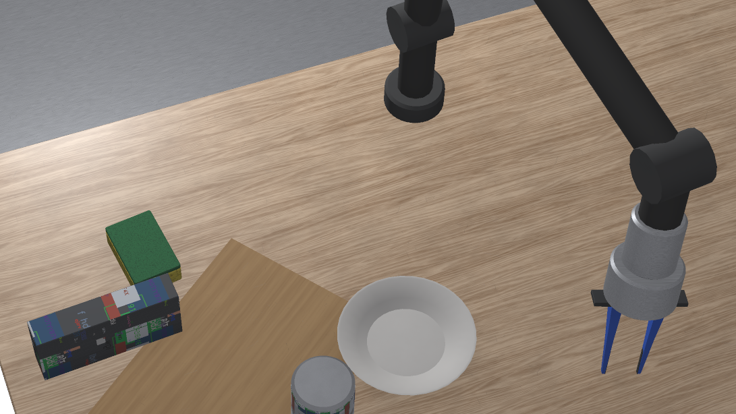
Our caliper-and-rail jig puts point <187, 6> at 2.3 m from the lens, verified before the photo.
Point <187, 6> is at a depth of 2.3 m.
